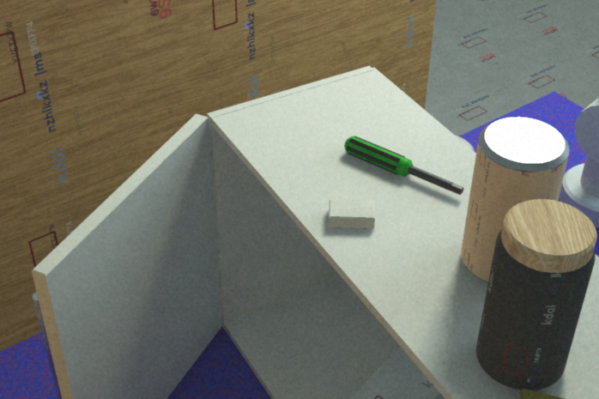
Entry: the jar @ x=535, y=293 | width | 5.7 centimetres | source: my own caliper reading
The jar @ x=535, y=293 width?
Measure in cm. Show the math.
True size = 5.7 cm (given)
There's nothing to calculate: the width is 5.7 cm.
